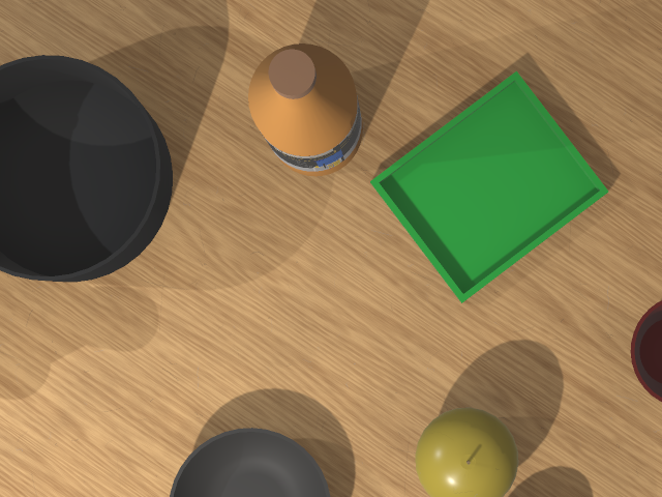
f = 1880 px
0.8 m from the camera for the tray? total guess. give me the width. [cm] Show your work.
Depth ~ 149.4 cm
Endpoints: (416, 242), (562, 131)
Size in pixels = sqrt((562 - 416)**2 + (242 - 131)**2) = 183 px
Actual size = depth * size in pixels / focal length = 149.4 * 183 / 1880 = 14.5 cm
